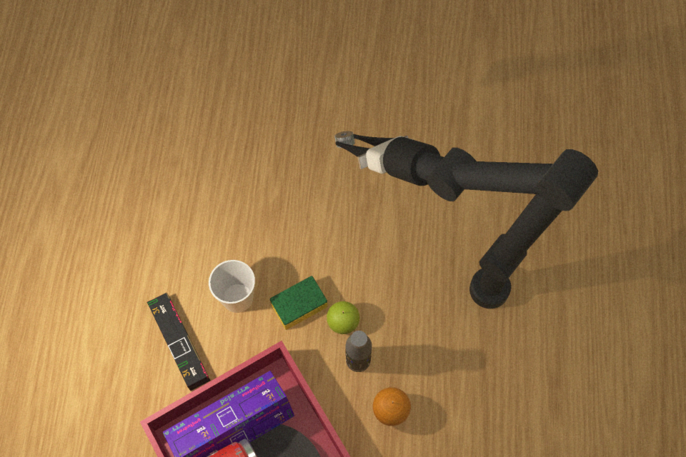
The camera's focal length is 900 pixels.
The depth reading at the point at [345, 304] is 5.8 ft.
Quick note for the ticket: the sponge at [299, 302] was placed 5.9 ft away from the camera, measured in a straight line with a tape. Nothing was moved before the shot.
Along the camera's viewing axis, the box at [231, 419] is 5.4 ft out.
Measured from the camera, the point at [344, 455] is 5.4 ft away.
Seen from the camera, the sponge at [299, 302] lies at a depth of 5.9 ft.
